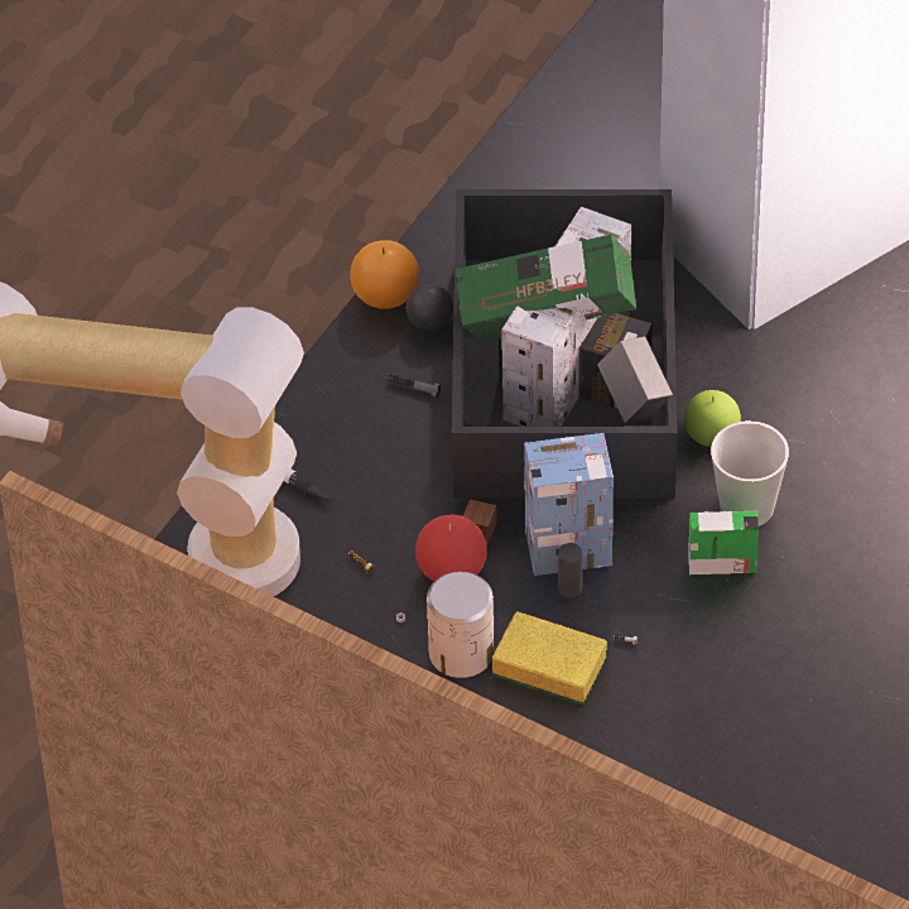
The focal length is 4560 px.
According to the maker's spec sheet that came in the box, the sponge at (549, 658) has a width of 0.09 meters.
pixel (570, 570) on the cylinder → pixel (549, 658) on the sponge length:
0.13 meters
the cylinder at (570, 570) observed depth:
5.79 meters
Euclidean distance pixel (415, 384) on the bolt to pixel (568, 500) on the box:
0.39 meters
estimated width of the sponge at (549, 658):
0.09 meters
